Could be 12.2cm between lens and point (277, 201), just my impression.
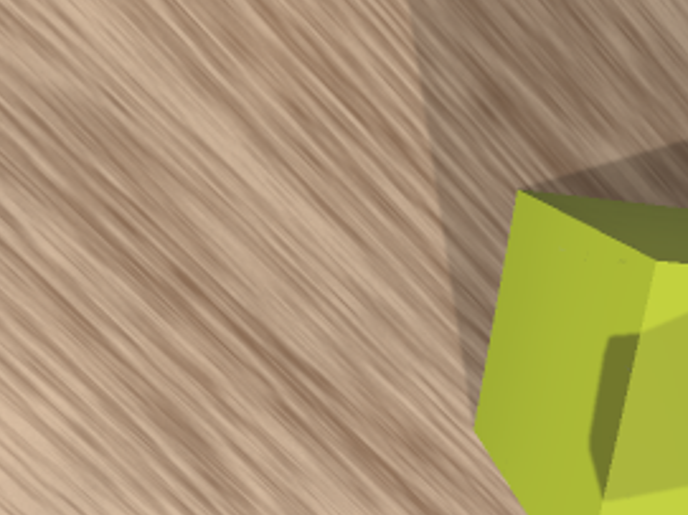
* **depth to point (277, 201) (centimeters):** 17
